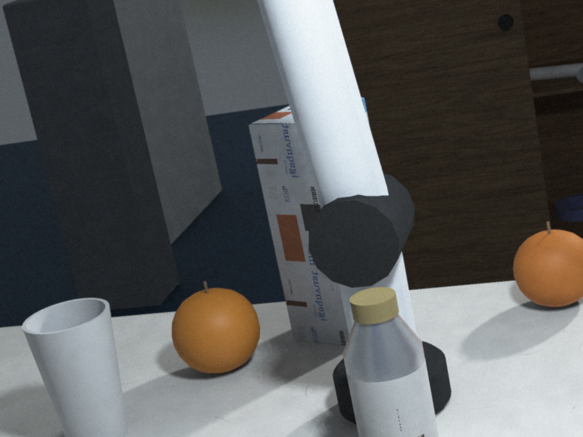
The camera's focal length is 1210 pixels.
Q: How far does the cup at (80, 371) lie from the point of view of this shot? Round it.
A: approximately 0.89 meters
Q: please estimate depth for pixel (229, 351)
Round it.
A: approximately 0.98 meters
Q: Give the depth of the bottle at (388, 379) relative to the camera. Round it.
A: approximately 0.76 meters
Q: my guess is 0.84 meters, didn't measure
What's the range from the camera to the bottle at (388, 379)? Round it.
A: approximately 0.76 meters
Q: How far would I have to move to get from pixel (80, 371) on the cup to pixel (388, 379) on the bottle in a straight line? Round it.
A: approximately 0.25 meters
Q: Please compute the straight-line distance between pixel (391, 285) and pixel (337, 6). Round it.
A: approximately 1.47 meters
